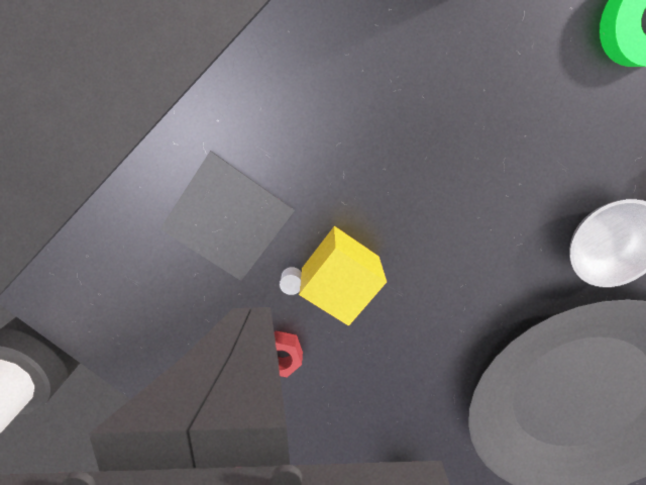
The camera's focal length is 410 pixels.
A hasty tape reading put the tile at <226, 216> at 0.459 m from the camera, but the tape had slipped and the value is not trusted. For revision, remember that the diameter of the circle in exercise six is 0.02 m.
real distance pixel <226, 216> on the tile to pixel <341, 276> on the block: 0.121 m
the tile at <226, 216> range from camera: 0.377 m
